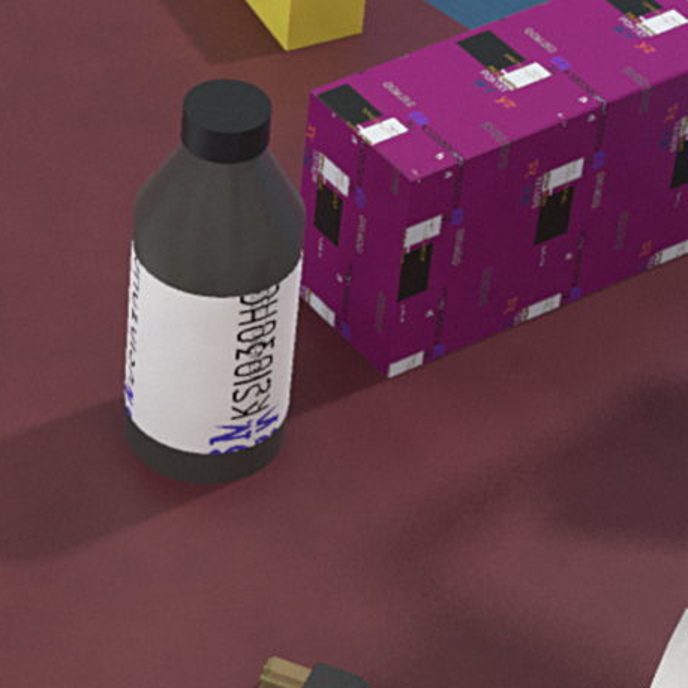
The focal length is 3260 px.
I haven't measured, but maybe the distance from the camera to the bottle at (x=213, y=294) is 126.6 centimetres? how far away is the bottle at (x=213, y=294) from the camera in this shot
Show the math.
Physical span ≈ 5.8 cm
Endpoints: (131, 277), (299, 286)
Span in the image = √((299 - 131)² + (286 - 277)²) = 168 px
Distance from the camera = focal length × physical span / span in the image = 3260 × 5.8 / 168 = 112.5 cm
